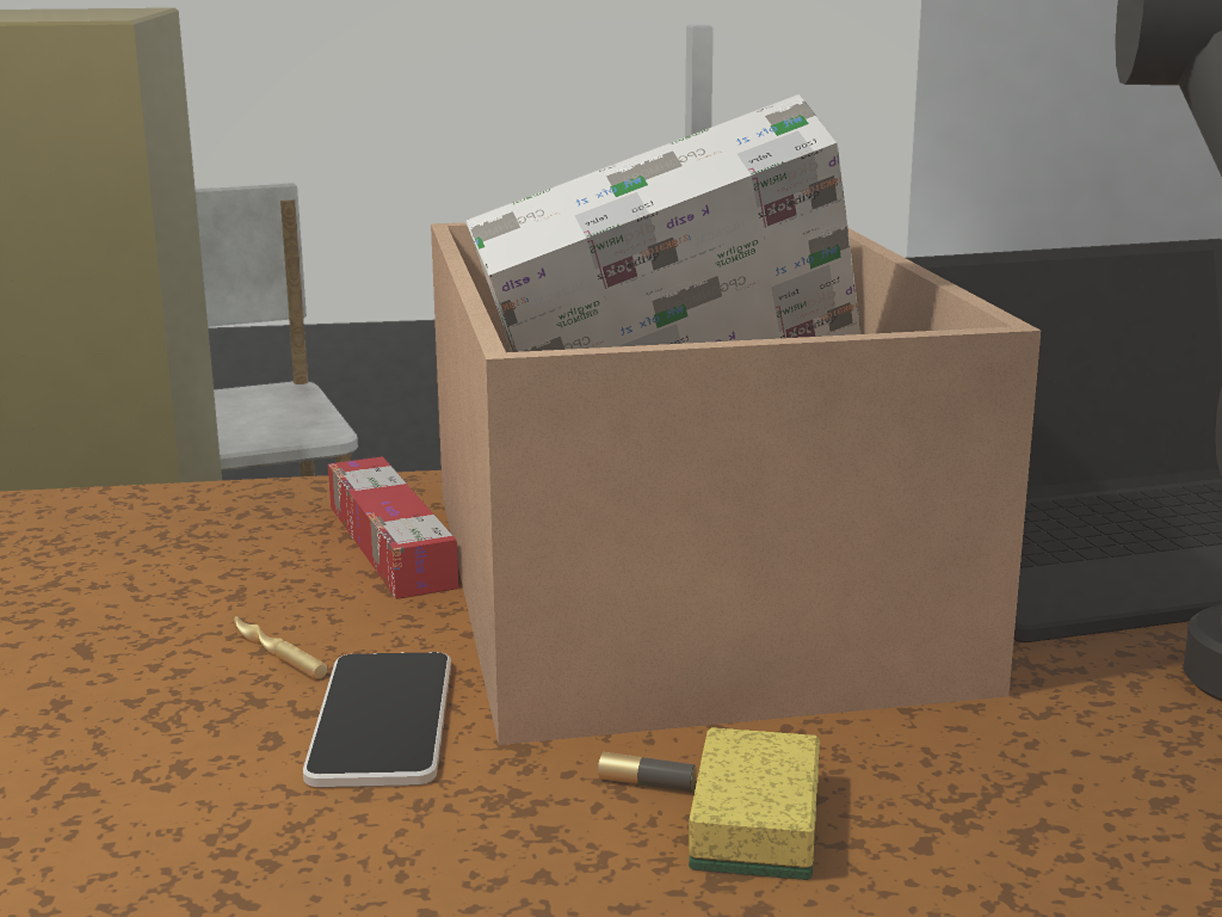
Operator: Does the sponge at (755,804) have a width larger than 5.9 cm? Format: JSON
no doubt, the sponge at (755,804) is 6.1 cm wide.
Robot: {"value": true}
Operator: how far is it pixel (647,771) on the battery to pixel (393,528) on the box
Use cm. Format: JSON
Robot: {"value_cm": 34.7}
